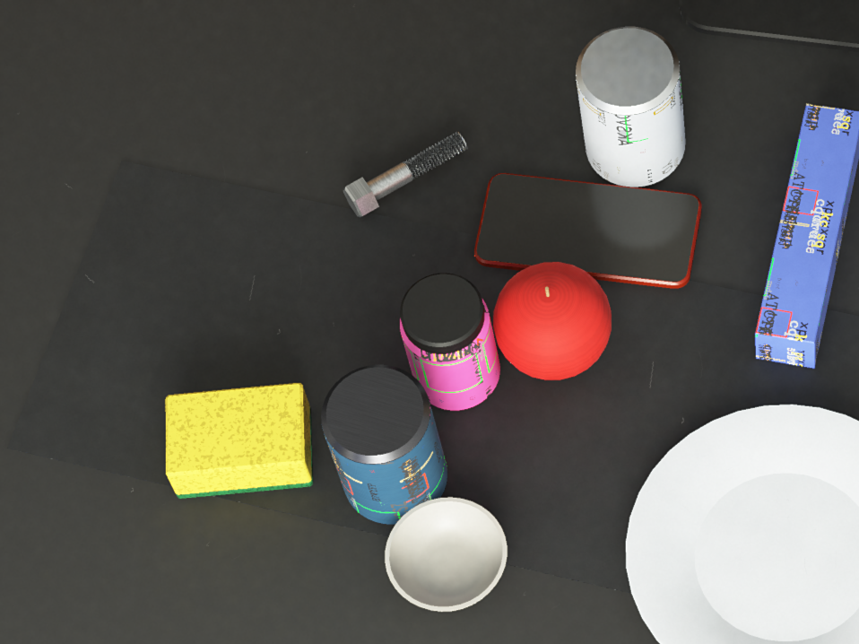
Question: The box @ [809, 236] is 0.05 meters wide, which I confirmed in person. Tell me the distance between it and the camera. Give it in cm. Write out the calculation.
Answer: True size = 5.0 cm (from the question)
Edge pixels: (778, 228), (840, 241)
Size in pixels = √((840 − 778)² + (241 − 228)²) = 63 px
Focal length ≈ 2880 px
Depth = focal length × true size ÷ size in pixels = 2880 × 5.0 ÷ 63 = 228.6 cm
